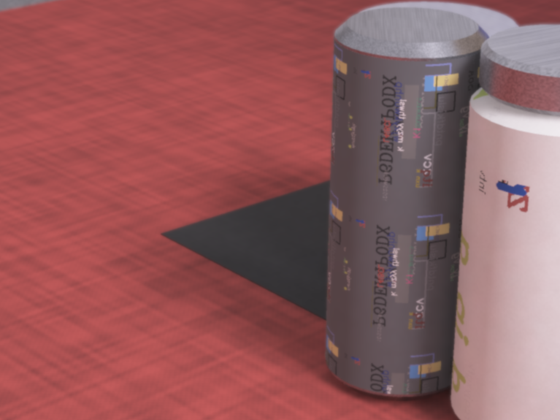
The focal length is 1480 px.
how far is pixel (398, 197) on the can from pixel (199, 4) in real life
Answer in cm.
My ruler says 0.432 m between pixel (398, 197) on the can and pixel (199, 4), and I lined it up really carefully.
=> 43.2 cm
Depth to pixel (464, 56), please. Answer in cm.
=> About 36.9 cm
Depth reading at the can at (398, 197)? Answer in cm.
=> About 37.9 cm
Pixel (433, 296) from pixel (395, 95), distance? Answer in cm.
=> About 5.7 cm
